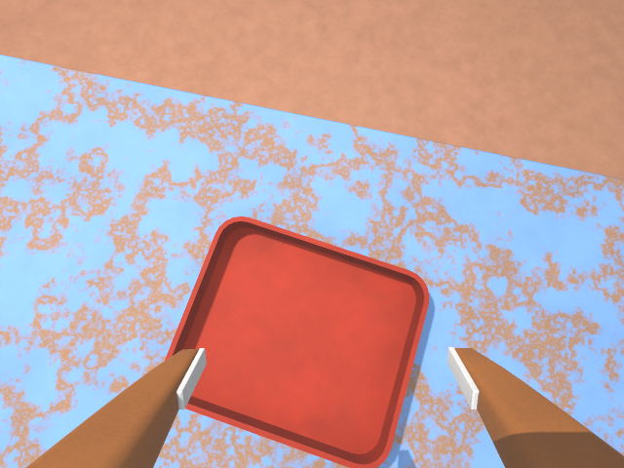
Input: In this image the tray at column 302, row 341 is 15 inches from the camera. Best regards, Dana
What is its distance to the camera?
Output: 15 inches
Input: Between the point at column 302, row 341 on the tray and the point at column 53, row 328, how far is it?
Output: 9.5 inches
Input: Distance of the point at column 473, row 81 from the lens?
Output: 54.9 inches
